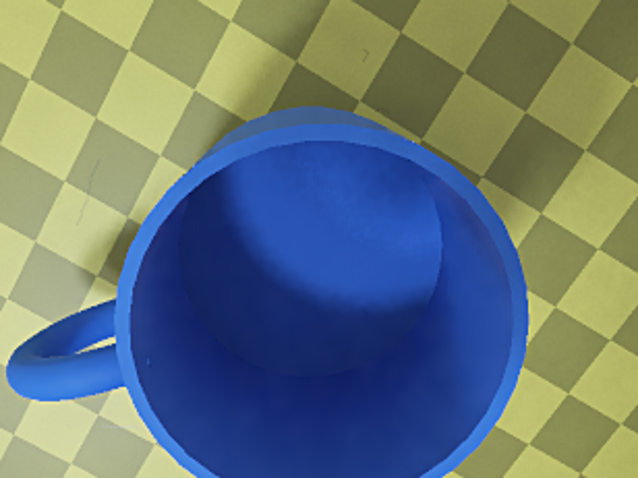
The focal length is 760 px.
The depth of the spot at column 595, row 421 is 241 millimetres.
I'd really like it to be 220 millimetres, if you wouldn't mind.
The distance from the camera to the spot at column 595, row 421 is 241 millimetres.
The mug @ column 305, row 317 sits 226 millimetres from the camera.
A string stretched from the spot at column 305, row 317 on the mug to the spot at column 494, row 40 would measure 92 millimetres.
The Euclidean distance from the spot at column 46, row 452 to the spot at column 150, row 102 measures 116 millimetres.
